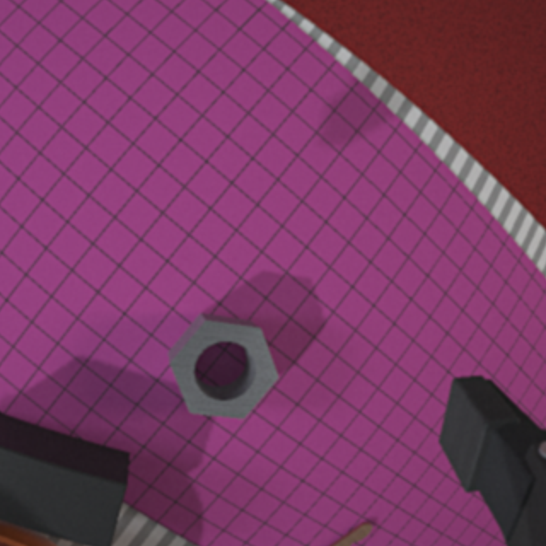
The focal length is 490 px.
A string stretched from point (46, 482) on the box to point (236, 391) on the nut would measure 0.09 m.
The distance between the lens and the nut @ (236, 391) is 0.2 m.
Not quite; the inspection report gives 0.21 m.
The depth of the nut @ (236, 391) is 0.21 m.
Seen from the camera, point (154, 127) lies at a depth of 0.21 m.
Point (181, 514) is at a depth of 0.22 m.
